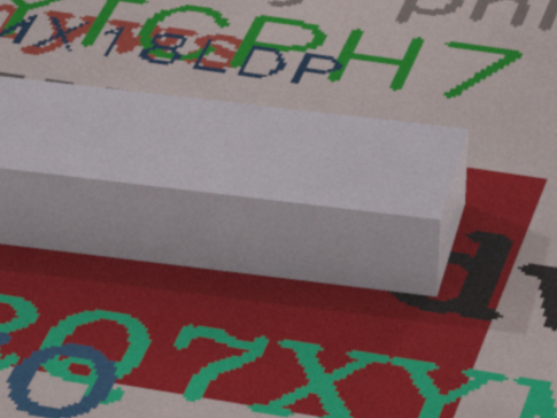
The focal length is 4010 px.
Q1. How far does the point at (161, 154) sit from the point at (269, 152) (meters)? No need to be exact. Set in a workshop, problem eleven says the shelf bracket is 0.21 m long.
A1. 0.02

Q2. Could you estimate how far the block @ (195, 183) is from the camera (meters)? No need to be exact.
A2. 0.66

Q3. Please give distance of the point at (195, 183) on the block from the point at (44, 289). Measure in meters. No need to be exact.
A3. 0.03

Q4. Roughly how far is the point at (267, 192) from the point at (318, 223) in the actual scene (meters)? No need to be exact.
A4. 0.01

